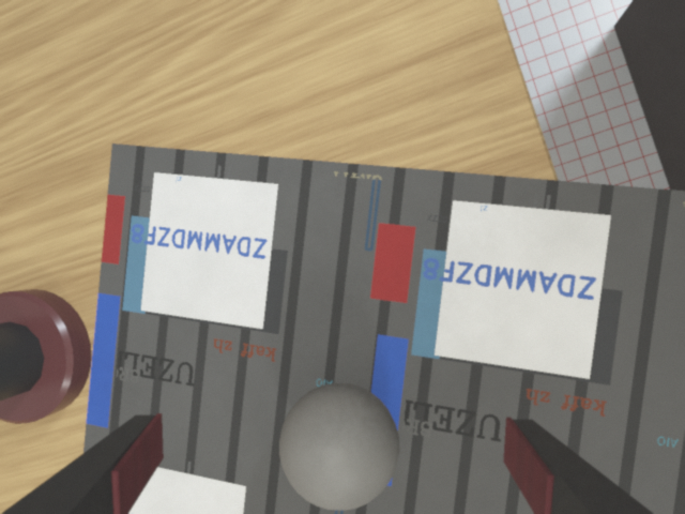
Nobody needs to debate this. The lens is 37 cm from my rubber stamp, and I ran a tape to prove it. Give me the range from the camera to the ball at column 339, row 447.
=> The camera is 26.1 cm from the ball at column 339, row 447.
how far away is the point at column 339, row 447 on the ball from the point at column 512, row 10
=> About 103.3 cm, straight-line.
